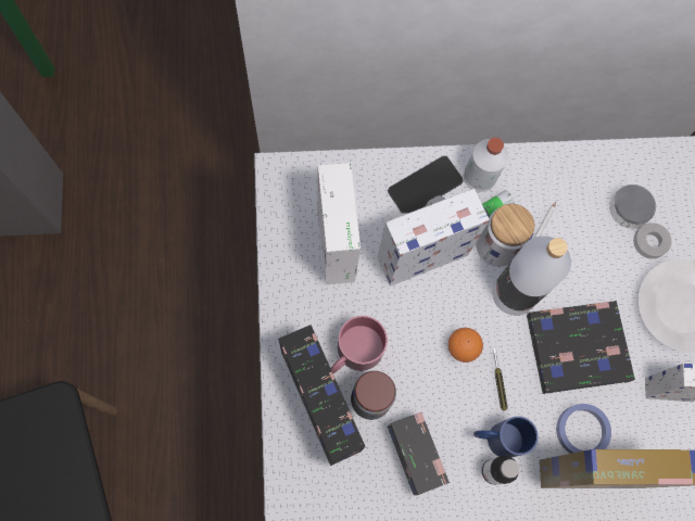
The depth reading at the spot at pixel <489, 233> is 5 ft.
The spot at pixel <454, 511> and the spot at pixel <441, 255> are 1.5 ft apart.
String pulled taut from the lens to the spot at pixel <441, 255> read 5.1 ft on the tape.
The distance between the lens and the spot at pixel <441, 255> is 5.1 ft.
